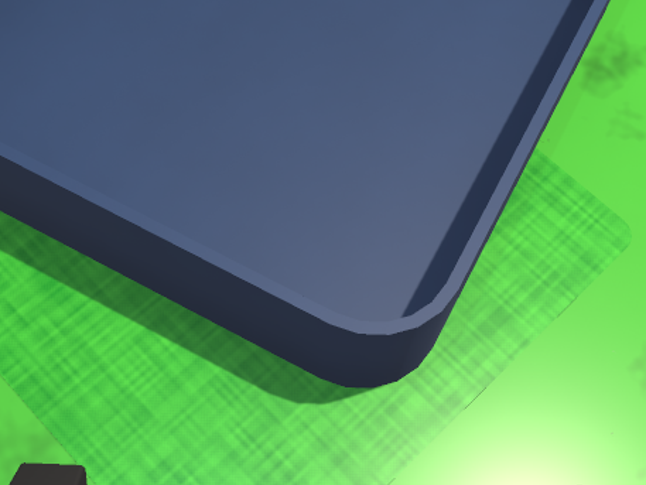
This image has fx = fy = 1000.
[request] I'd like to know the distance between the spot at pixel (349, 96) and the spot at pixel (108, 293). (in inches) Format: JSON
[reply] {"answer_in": 5.5}
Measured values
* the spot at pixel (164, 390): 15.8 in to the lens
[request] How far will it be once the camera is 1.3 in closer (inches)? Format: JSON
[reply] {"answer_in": 14.5}
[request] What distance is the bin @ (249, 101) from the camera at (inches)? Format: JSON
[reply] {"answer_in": 18.2}
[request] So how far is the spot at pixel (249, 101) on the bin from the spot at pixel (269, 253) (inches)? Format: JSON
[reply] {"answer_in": 3.1}
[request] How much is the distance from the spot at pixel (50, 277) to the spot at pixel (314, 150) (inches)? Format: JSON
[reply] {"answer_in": 5.1}
